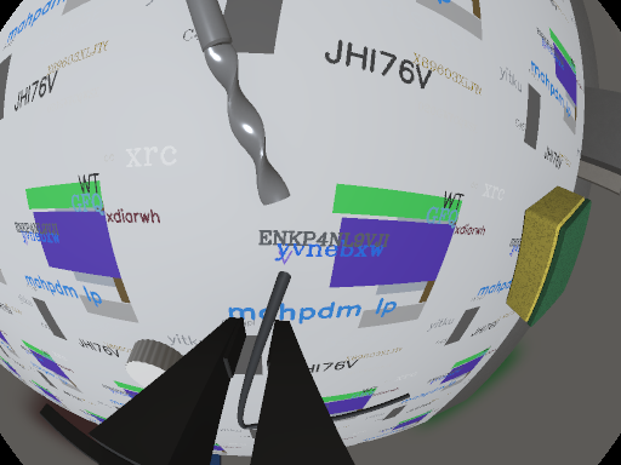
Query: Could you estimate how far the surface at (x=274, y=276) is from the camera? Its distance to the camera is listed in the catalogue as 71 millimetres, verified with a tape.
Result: Using the given value, 71 millimetres.
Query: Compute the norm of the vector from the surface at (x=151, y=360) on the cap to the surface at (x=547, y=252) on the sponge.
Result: I get 187 millimetres.
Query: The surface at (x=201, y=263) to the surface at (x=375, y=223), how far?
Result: Straight line: 55 millimetres.
